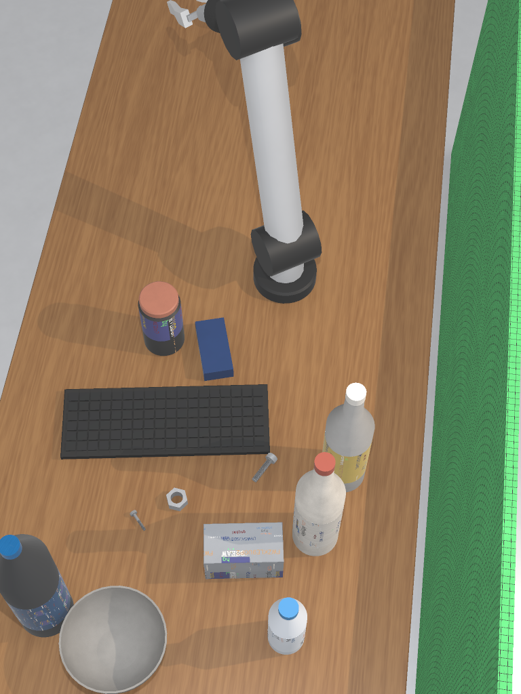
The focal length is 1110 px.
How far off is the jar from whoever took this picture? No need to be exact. 189 cm
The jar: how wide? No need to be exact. 7 cm
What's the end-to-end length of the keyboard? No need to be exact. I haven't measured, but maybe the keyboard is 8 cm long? 36 cm
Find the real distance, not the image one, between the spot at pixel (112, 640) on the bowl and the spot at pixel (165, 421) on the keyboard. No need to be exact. 38 cm
